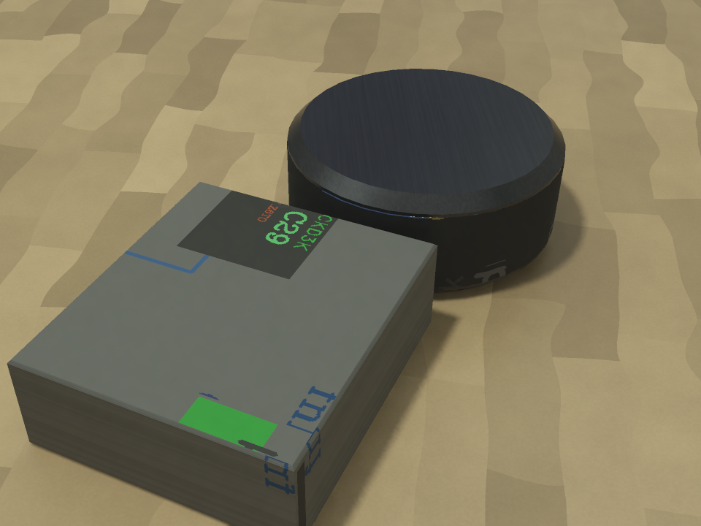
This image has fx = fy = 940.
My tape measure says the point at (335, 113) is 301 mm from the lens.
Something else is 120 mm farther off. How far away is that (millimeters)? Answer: 421 mm
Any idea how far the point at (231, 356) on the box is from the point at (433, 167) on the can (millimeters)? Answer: around 91 mm
